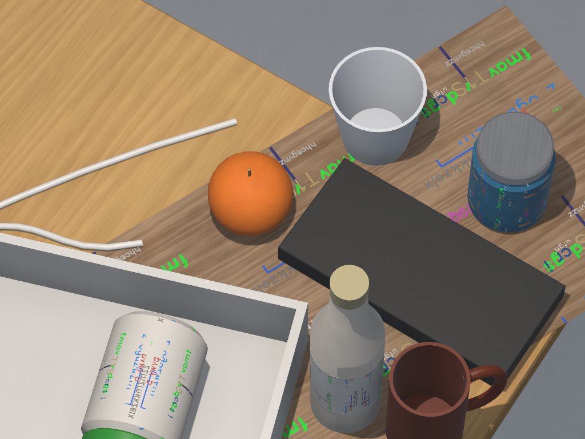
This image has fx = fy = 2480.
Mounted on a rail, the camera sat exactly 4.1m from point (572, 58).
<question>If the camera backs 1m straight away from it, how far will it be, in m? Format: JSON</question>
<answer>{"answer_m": 5.1}</answer>
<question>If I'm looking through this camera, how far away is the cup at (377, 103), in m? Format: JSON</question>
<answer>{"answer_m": 2.78}</answer>
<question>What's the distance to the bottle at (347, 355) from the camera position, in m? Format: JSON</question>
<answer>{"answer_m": 2.45}</answer>
